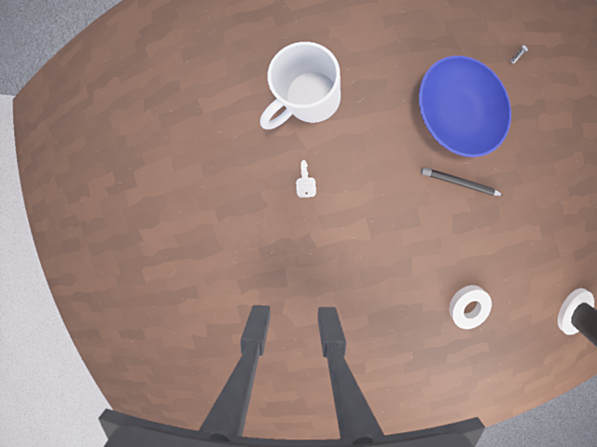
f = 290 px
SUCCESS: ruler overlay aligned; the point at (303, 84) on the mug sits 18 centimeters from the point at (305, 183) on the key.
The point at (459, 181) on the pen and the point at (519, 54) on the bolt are 30.5 centimeters apart.
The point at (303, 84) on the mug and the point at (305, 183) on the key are 18 centimeters apart.
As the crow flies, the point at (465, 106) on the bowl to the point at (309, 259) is 40.9 centimeters.
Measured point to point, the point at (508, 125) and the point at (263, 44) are 46.5 centimeters apart.
